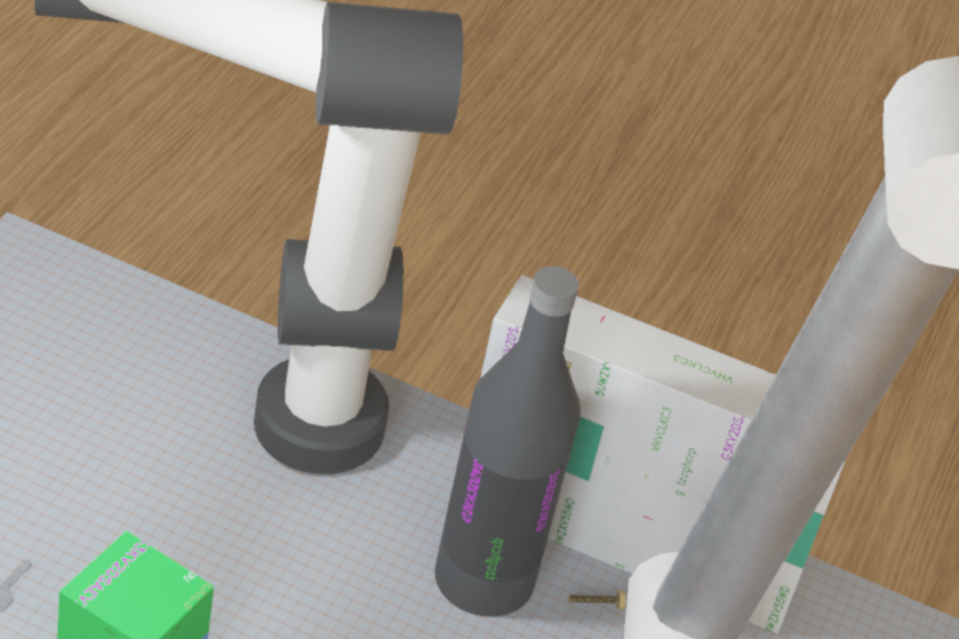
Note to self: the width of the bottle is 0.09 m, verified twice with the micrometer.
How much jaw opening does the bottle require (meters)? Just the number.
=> 0.09
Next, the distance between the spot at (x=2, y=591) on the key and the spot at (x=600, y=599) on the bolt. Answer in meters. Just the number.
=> 0.52
